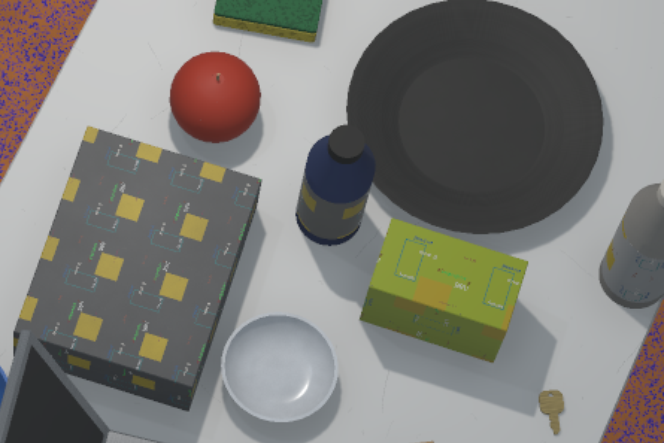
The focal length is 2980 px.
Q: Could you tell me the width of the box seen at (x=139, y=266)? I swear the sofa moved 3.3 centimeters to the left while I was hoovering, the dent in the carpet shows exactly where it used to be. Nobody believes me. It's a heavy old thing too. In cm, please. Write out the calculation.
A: Depth ≈ 250.3 cm
Edges: (48, 237), (226, 297)
Size in pixels = √((226 − 48)² + (297 − 237)²) = 188 px
True size = depth × size in pixels ÷ focal length = 250.3 × 188 ÷ 2980 = 15.8 cm
